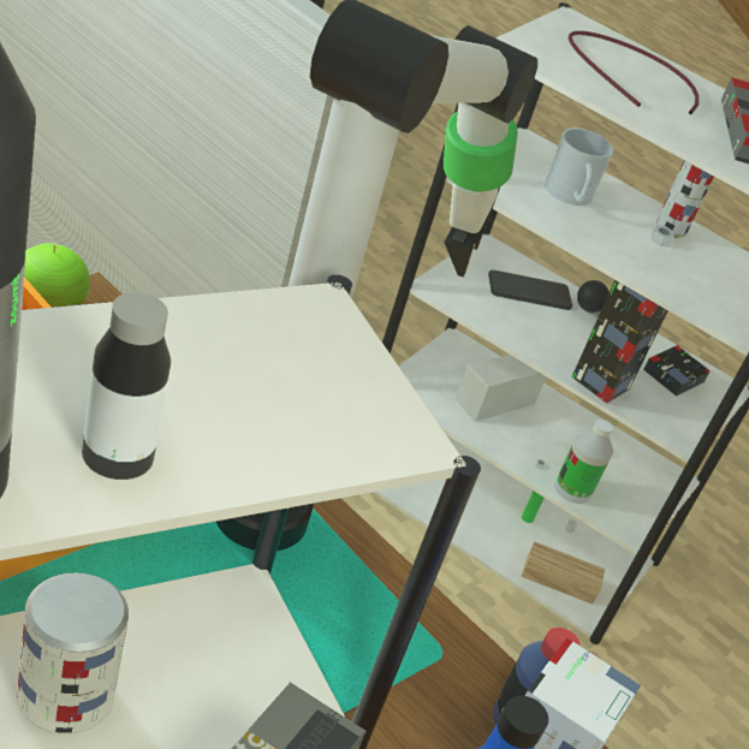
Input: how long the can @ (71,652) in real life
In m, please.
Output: 0.124
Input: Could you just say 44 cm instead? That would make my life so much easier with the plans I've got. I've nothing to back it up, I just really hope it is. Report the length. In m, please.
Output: 0.124
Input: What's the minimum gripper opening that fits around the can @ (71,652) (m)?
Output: 0.07
